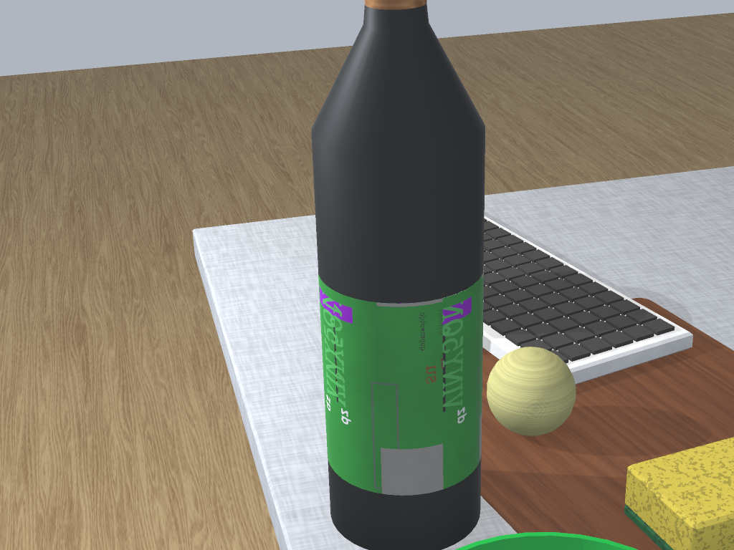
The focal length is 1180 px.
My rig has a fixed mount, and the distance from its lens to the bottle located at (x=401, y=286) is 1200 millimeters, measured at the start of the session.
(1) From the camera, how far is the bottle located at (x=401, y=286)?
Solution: 1200 millimeters
